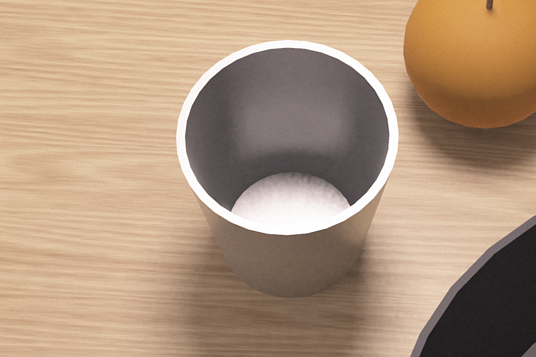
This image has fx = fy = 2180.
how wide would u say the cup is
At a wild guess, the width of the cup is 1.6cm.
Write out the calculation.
Distance from the camera: about 77.0 cm
Opposite edges: (202, 209), (395, 114)
Size in the image = sqrt((395 - 202)^2 + (209 - 114)^2) = 215 px
True size = distance from the camera * size in the image / focal length = 77.0 * 215 / 2180 = 7.6 cm
